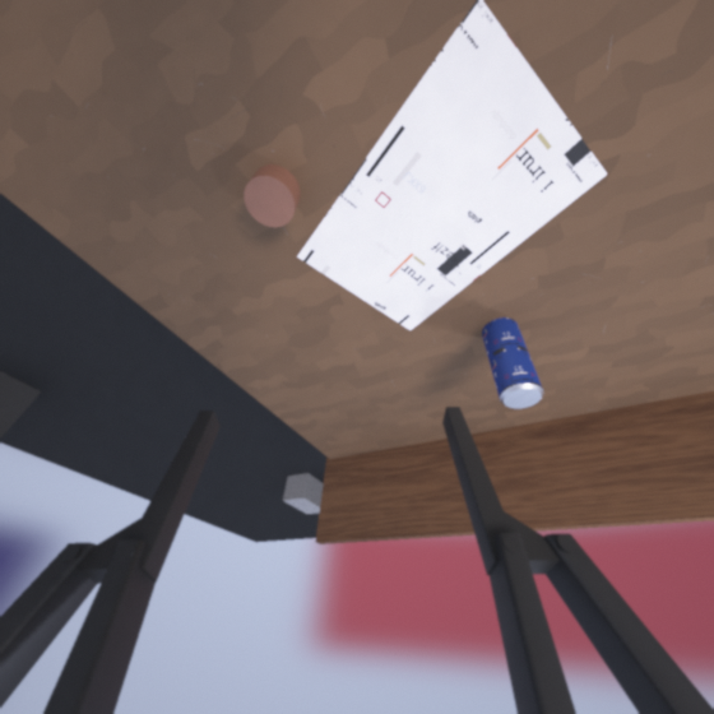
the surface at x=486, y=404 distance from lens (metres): 0.67
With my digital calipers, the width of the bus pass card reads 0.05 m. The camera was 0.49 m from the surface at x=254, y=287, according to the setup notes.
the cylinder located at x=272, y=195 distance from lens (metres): 0.36
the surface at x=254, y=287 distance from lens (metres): 0.49
